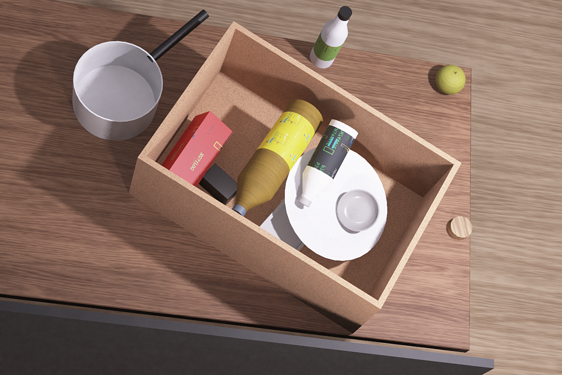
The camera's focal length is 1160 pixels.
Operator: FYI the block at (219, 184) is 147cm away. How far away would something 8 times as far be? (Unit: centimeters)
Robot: 1176
